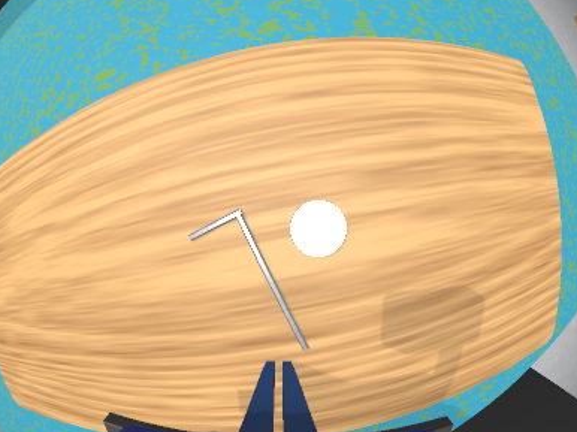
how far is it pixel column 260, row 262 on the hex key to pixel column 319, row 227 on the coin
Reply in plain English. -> About 29 millimetres, straight-line.
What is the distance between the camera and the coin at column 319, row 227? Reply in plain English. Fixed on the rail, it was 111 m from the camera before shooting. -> About 111 millimetres, going by the photo. Is 111 m a typo?
